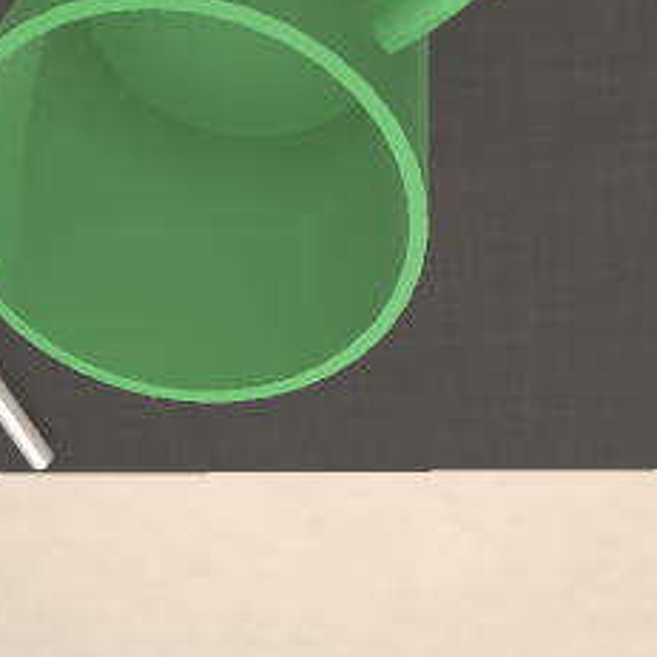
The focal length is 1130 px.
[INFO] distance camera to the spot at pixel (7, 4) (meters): 0.277
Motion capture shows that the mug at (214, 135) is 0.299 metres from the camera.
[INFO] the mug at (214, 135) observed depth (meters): 0.299
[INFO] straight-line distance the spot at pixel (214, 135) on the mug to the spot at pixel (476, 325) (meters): 0.098
